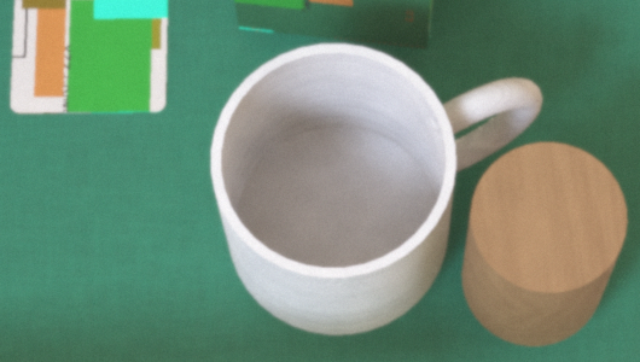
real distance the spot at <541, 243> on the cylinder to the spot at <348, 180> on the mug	10.3 cm
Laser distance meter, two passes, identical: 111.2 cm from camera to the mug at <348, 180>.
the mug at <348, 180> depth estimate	111.2 cm
